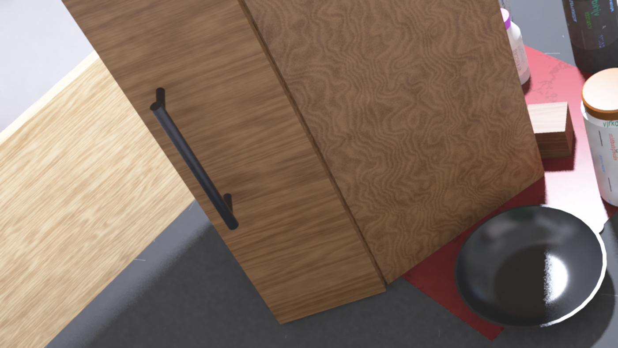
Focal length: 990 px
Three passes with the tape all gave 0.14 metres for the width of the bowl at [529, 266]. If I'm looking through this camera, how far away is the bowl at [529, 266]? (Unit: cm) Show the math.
Real size ~ 14.0 cm (given)
Edges: (454, 266), (605, 266)
Size in pixels = 605 - 454 = 151 px
Distance = focal length * real size / size in pixels = 990 * 14.0 / 151 = 91.8 cm
